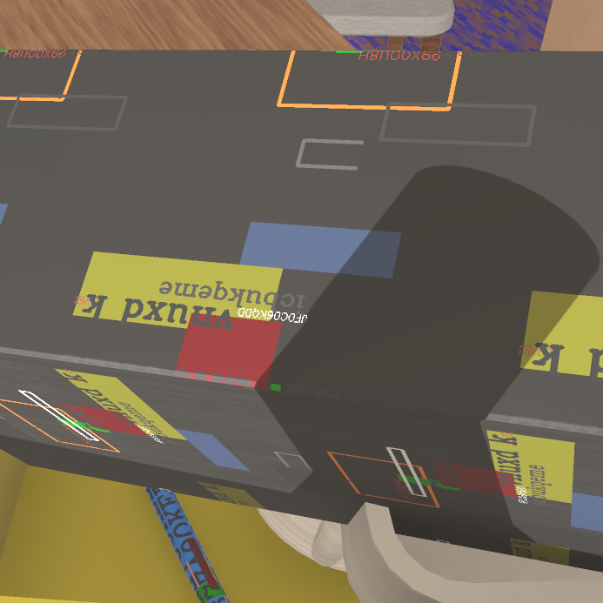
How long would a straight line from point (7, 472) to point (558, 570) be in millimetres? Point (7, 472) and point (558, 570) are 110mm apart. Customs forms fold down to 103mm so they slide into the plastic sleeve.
110
